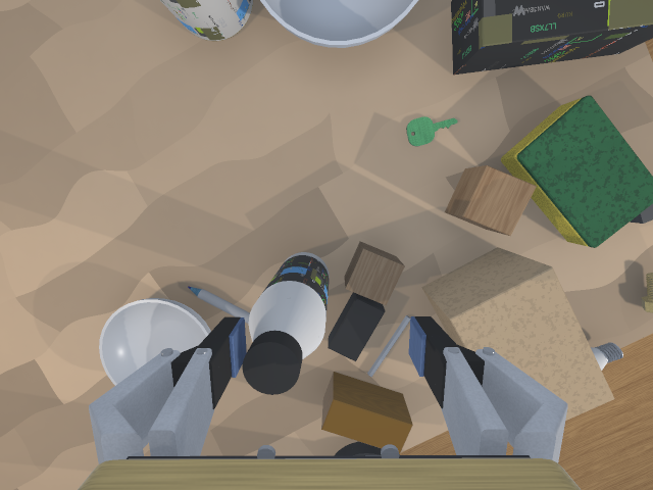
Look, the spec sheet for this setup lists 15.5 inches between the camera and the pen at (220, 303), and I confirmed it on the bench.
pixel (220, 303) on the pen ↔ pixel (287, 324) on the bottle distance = 8.2 inches
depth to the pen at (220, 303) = 15.5 inches
